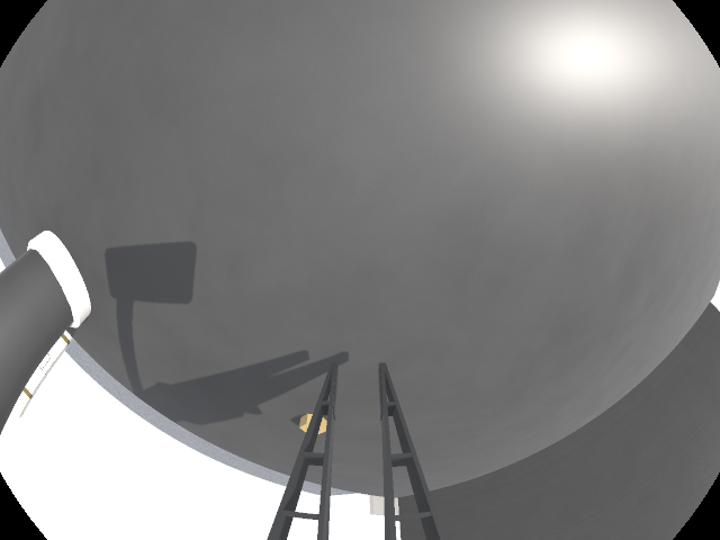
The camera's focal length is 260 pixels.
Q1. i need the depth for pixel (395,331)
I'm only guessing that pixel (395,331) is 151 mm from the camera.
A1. The camera is separated from pixel (395,331) by 135 mm.

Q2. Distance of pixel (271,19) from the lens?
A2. In camera coordinates, pixel (271,19) has a depth of 59 mm.

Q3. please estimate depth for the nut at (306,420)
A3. Measured from the camera, the nut at (306,420) is 179 mm away.

